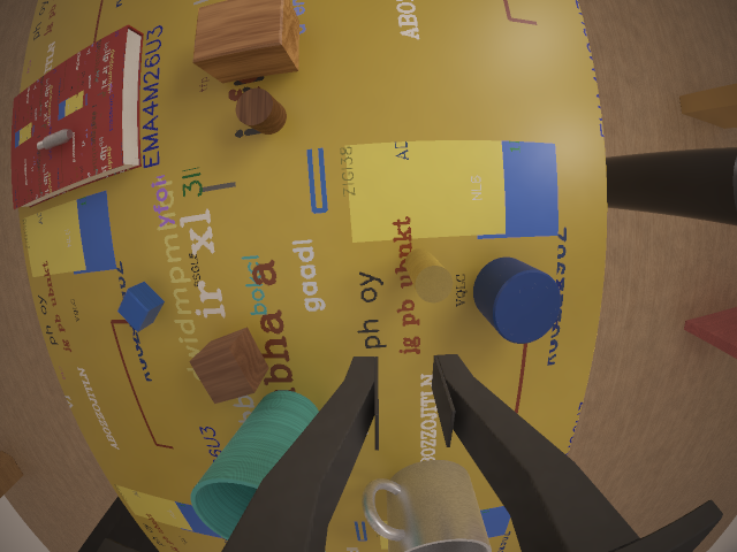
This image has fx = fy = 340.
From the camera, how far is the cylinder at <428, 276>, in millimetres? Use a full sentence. The depth at the cylinder at <428, 276> is 171 millimetres.
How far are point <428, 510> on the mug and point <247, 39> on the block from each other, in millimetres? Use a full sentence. A string stretched from point <428, 510> on the mug to point <247, 39> on the block would measure 344 millimetres.
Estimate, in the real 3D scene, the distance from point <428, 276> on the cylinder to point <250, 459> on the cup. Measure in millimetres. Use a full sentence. The Euclidean distance from point <428, 276> on the cylinder to point <250, 459> on the cup measures 143 millimetres.
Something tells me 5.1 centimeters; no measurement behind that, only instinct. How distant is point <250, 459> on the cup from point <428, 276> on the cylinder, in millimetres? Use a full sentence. In the real scene, point <428, 276> on the cylinder and point <250, 459> on the cup are separated by 143 millimetres, point to point.
